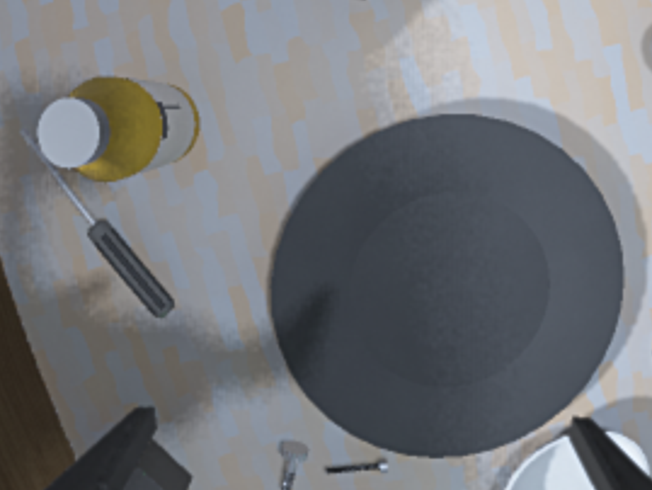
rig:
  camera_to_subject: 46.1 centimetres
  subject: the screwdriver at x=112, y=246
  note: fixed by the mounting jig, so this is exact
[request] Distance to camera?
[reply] 46.1 centimetres.
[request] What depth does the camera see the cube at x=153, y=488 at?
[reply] 47.3 centimetres.
